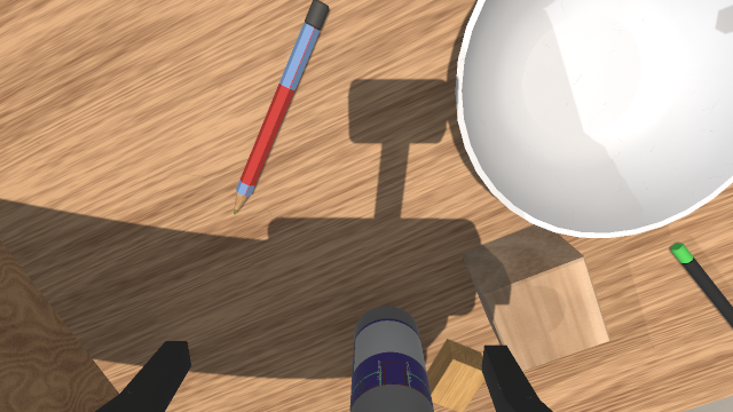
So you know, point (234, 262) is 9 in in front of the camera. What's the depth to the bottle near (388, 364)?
7.5 in.
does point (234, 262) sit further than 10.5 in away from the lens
Nope.
